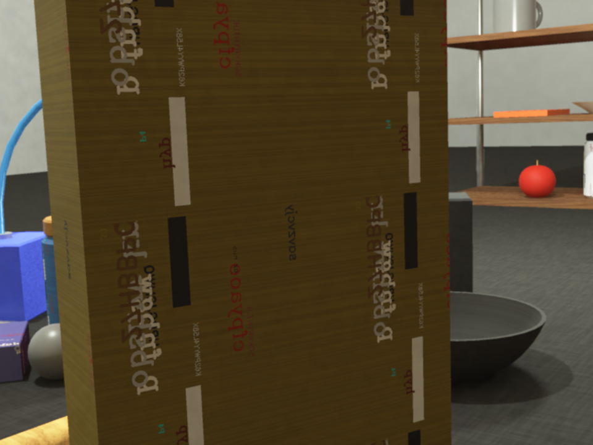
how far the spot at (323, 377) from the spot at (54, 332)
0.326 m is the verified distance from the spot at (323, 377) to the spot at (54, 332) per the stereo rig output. 0.326 m
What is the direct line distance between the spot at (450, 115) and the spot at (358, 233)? 4.34 m
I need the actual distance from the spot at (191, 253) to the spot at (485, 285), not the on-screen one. 0.673 m
